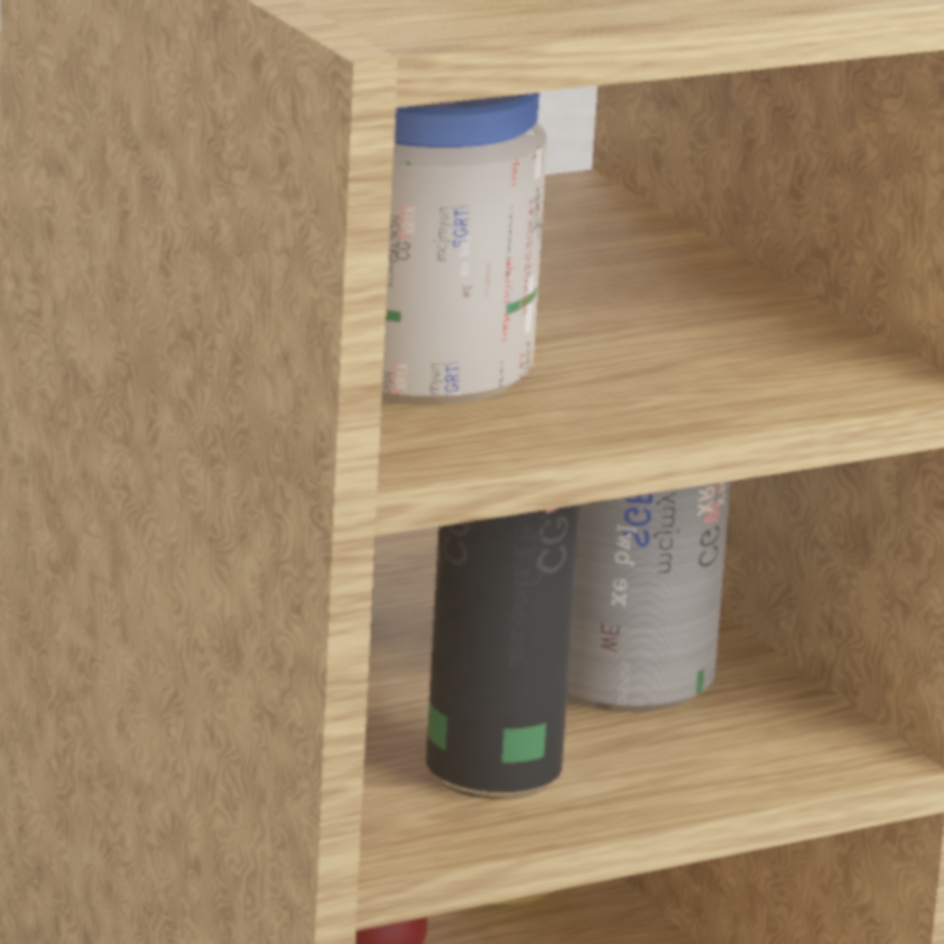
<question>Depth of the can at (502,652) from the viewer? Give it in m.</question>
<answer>About 1.62 meters.</answer>
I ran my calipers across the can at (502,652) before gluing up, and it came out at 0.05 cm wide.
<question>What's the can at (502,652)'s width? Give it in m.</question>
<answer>About 0.05 meters, going by the photo. Is 0.05 cm a typo?</answer>
